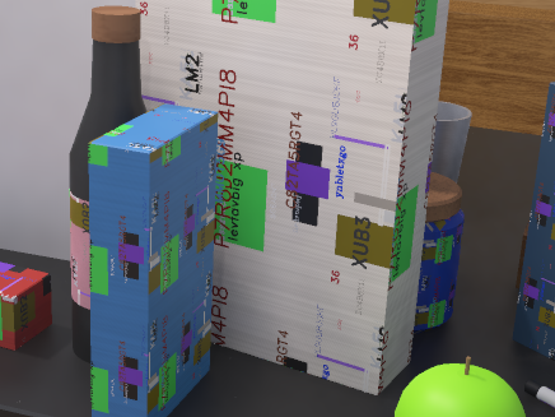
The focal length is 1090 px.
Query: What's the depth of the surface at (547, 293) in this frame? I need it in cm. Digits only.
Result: 75.5
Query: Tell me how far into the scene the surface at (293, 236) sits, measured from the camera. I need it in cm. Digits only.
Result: 70
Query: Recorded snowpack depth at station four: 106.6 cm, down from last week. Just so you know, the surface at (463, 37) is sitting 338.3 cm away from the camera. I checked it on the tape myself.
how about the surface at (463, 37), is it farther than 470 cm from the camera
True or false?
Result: false
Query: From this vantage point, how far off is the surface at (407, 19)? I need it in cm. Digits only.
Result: 65.1
